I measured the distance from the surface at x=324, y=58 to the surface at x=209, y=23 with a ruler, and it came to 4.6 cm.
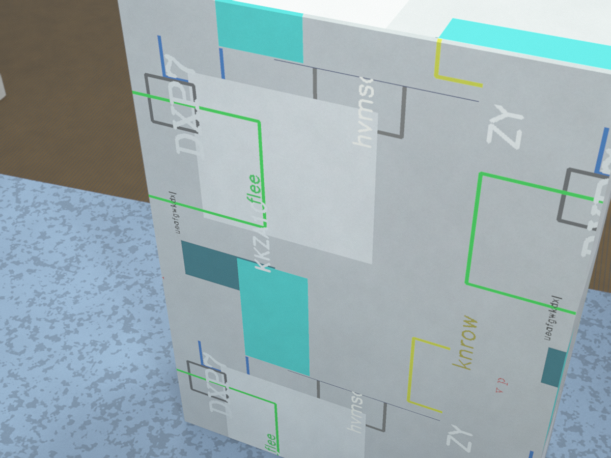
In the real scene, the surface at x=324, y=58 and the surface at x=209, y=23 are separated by 4.6 cm, point to point.
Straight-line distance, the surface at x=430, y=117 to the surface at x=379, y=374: 14 cm.
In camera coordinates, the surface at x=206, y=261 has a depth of 40.5 cm.
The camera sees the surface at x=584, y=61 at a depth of 27.8 cm.
